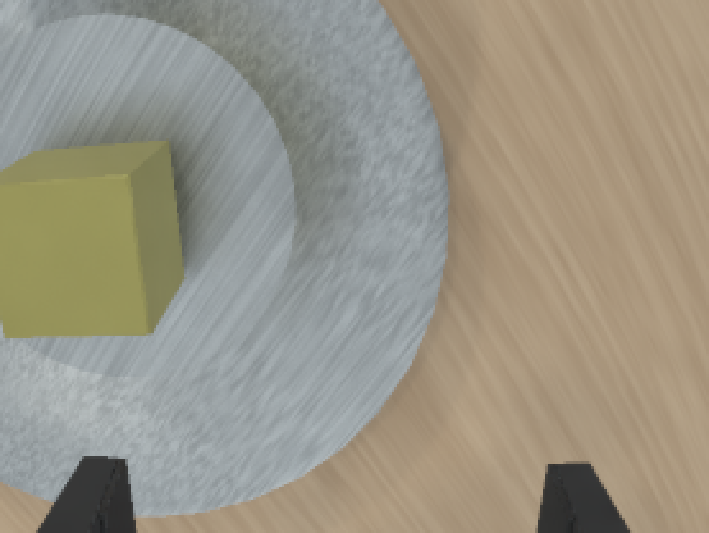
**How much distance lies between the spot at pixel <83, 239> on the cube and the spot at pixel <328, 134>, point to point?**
76 mm

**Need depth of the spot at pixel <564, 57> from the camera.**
244 mm

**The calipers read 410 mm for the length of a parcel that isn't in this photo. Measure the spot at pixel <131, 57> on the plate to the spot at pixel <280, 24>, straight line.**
47 mm

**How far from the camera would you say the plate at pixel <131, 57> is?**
243 mm

